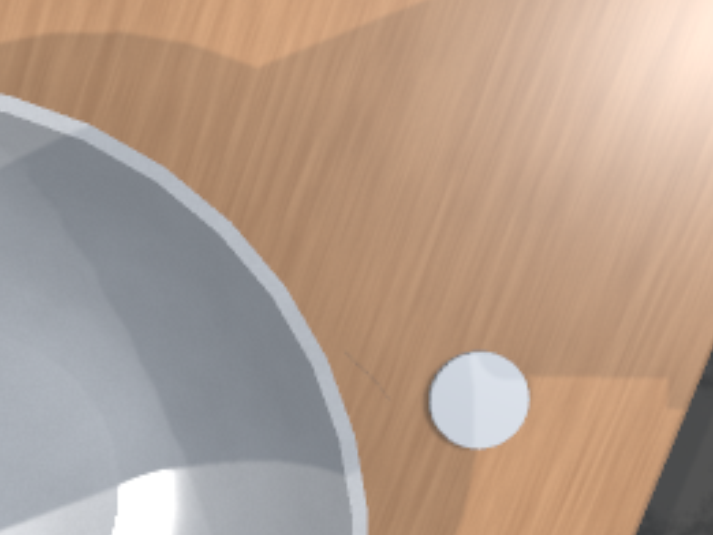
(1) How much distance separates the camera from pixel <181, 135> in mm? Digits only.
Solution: 223
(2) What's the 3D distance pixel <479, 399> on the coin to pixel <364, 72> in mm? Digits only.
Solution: 80
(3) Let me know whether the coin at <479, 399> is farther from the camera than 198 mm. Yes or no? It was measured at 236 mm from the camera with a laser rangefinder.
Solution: Yes.
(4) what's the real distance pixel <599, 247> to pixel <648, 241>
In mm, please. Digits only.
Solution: 11
